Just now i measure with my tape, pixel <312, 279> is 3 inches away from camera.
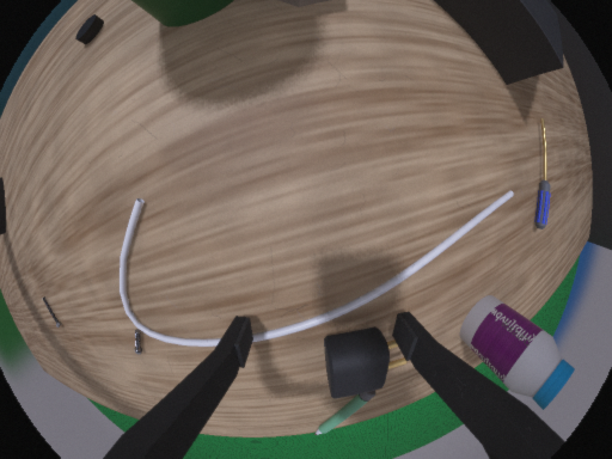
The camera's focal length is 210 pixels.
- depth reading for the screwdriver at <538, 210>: 3 inches
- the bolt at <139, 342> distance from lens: 3 inches
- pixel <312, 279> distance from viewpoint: 3 inches
